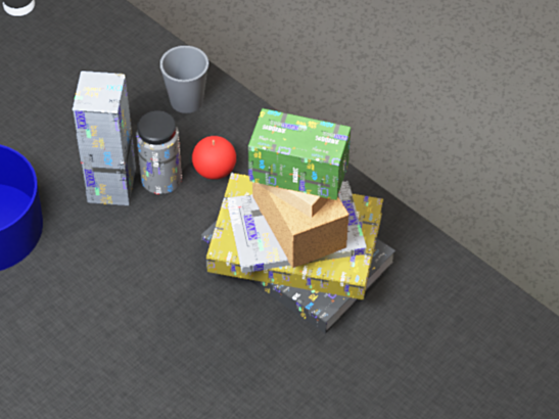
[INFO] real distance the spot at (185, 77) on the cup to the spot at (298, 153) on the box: 0.46 m
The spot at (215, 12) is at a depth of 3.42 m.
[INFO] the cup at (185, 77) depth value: 2.39 m
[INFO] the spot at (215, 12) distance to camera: 3.42 m
